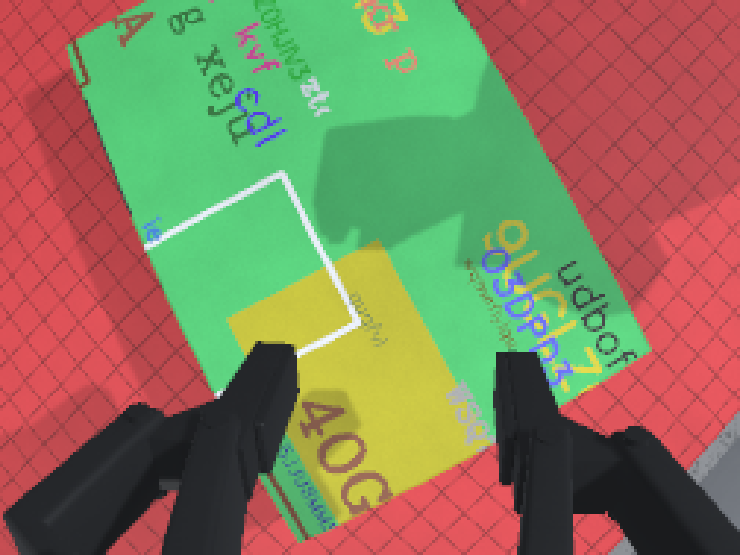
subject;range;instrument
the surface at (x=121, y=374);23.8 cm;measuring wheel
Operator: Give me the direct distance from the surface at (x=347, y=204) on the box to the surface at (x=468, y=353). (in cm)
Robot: 5.4 cm.
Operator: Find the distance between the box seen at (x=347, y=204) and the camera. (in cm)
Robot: 19.5 cm.
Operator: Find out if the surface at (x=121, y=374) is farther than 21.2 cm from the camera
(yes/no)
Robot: Yes.
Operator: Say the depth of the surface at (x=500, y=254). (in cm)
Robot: 19.3 cm.
